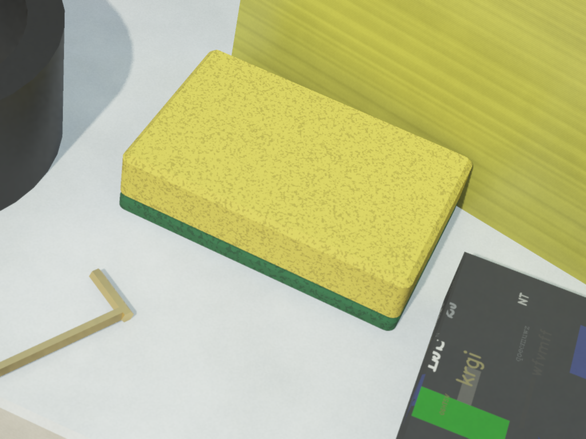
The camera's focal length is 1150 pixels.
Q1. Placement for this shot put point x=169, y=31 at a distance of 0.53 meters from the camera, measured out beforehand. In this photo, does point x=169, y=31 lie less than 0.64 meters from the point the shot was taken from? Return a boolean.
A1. true

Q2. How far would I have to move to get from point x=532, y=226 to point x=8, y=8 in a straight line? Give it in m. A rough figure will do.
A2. 0.23 meters

